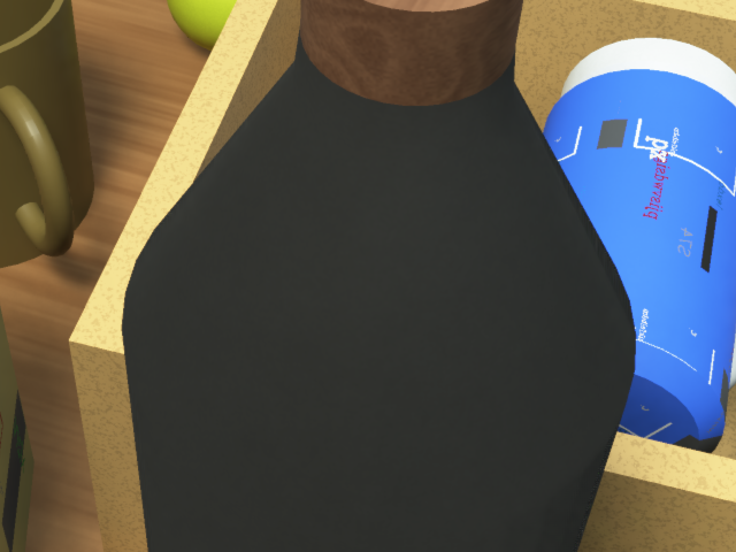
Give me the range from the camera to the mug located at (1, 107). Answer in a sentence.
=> It's 0.486 m away.
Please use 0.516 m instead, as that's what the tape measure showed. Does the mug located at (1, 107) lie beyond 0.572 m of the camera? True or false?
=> false
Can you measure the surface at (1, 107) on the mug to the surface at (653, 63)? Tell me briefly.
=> Straight line: 0.227 m.
